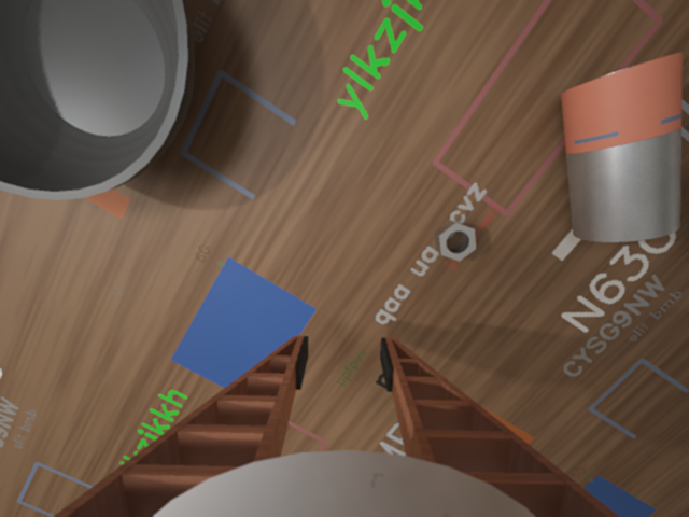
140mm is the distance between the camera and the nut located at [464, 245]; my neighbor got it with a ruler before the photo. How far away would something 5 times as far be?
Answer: 700mm
